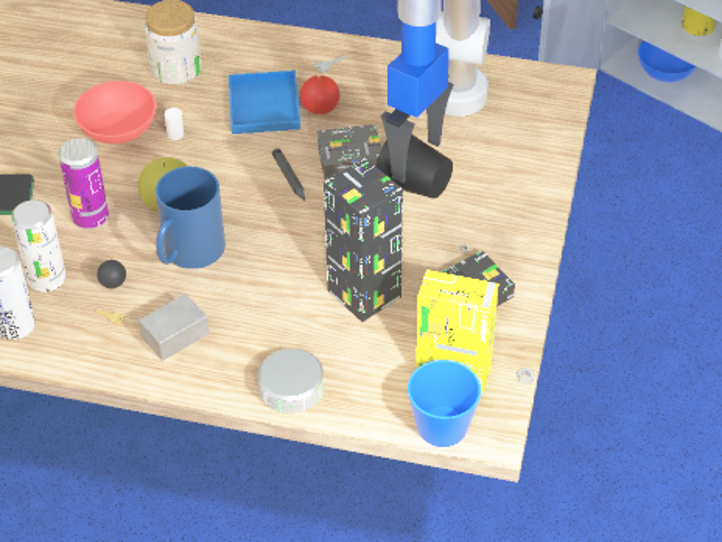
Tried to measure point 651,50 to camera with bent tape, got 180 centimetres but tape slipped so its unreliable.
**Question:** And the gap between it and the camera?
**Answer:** 353 centimetres from the camera.

